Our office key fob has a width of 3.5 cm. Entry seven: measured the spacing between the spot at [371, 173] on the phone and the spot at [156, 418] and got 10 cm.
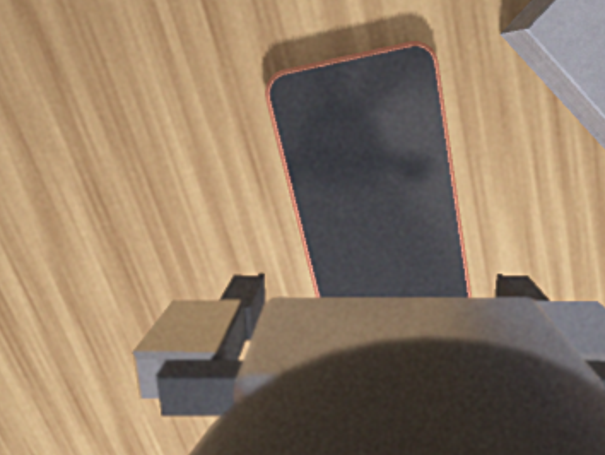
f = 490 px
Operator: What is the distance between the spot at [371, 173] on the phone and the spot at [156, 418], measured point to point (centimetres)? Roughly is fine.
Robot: 10
